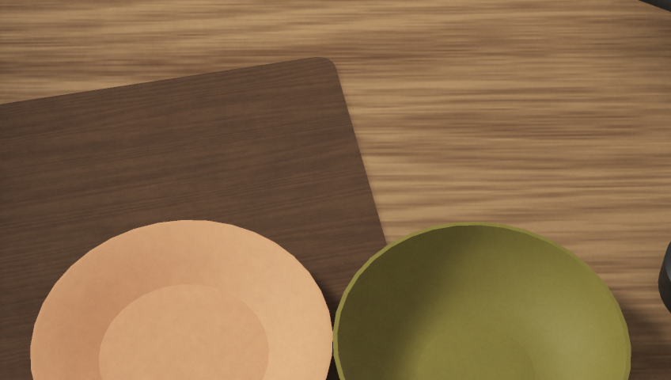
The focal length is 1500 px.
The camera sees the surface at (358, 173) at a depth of 112 centimeters.
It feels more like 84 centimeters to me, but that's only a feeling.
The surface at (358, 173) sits 112 centimeters from the camera.
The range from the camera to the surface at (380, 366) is 100 centimeters.
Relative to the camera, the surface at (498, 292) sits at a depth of 104 centimeters.
